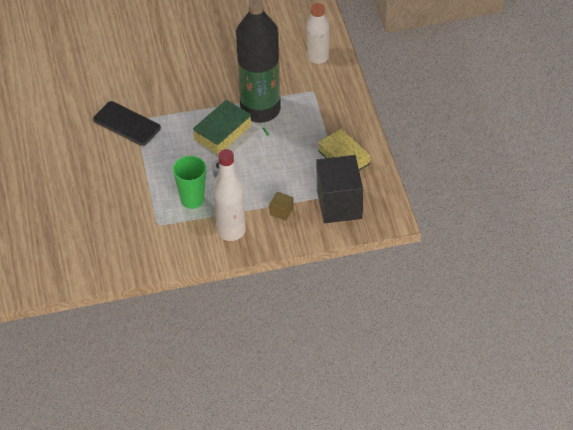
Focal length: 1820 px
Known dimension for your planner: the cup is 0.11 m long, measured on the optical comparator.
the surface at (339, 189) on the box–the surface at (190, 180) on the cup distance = 0.3 m
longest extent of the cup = 0.11 m
